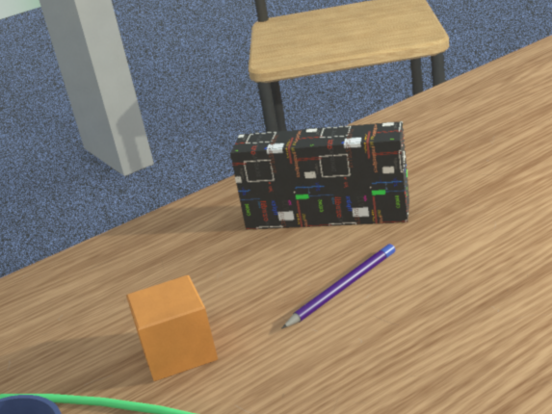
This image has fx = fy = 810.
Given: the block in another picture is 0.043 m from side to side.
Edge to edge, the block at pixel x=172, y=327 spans 0.05 m.
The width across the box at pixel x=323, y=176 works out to 0.1 m.
